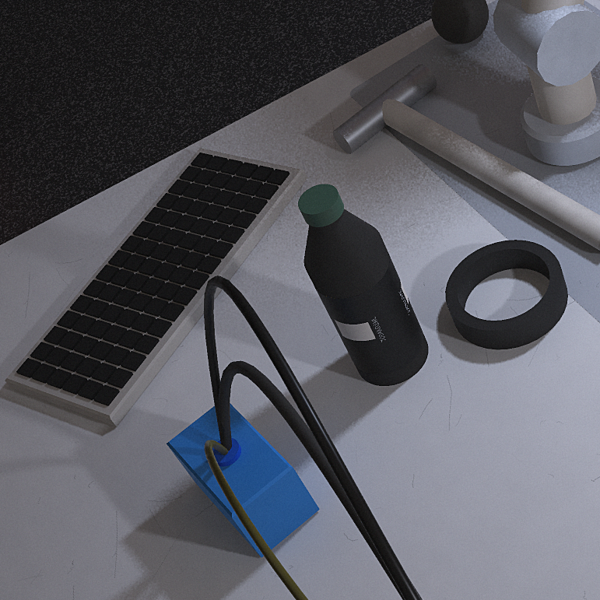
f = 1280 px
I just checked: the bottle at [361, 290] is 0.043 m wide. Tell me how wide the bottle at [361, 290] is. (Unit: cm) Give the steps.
Actual size ~ 4.3 cm (as stated)
Answer: 4.3 cm
